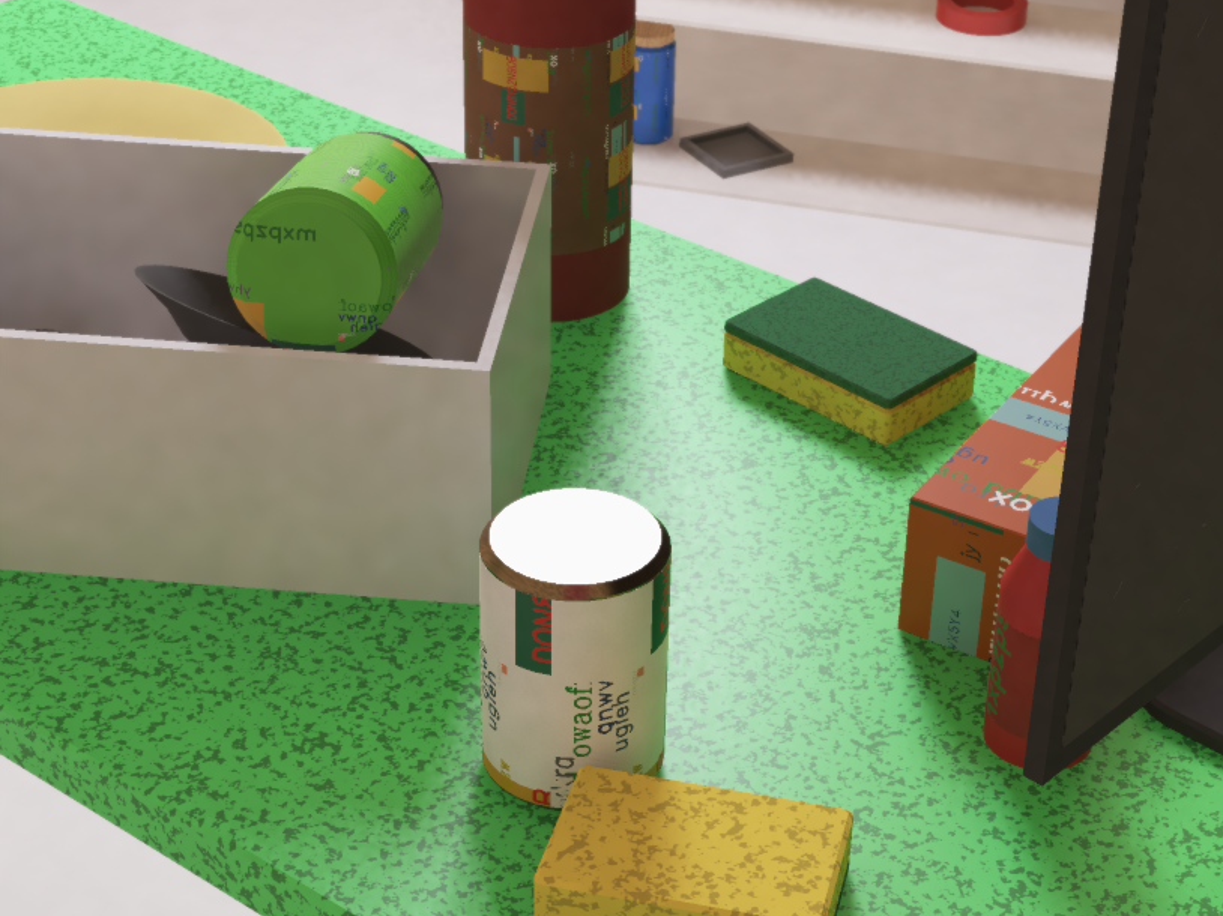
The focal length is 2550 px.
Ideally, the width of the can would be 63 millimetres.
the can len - 113 millimetres.
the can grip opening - 72 millimetres.
